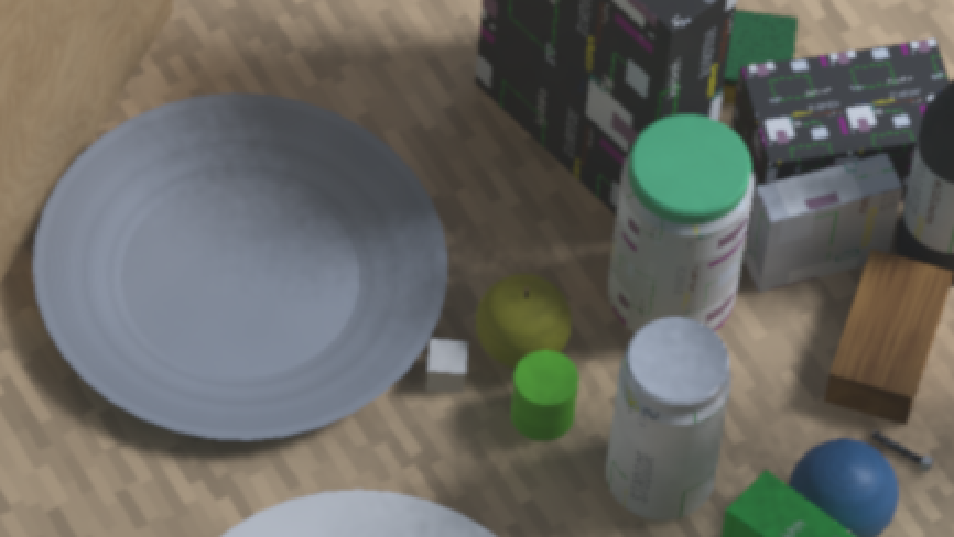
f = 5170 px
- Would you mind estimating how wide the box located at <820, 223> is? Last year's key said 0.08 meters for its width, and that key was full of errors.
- about 0.1 meters
